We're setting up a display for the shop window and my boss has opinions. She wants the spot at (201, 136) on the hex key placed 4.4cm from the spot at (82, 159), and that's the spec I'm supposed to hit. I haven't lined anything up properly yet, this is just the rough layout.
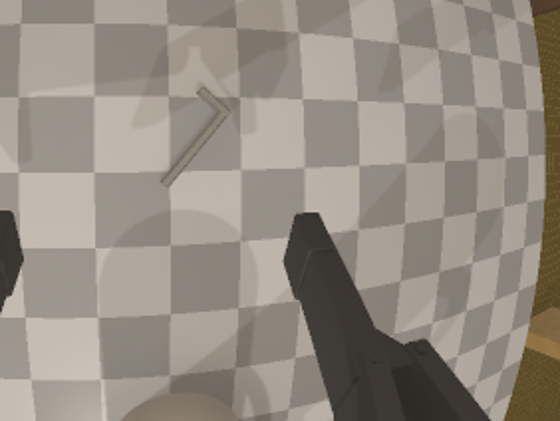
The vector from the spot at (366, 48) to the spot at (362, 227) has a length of 10.2cm.
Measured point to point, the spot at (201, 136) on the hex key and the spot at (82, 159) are 5.8cm apart.
